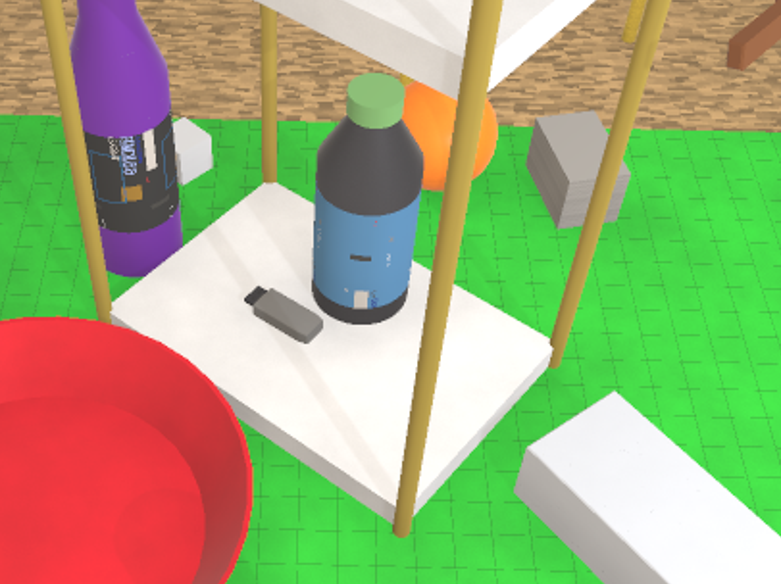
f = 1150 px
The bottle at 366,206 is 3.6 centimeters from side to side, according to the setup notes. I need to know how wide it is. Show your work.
True size = 3.6 cm (given)
So the width is 3.6 cm.
